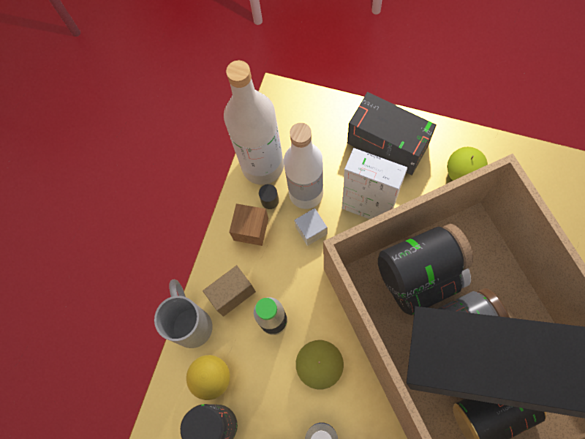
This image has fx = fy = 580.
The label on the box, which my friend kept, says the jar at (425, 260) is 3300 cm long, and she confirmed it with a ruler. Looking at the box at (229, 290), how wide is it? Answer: Approximately 6.5 cm.
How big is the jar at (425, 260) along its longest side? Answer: That 3300 cm doesn't fit this picture. I'd estimate 12.7 cm.
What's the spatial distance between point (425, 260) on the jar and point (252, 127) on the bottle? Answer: The distance is about 30.5 cm.
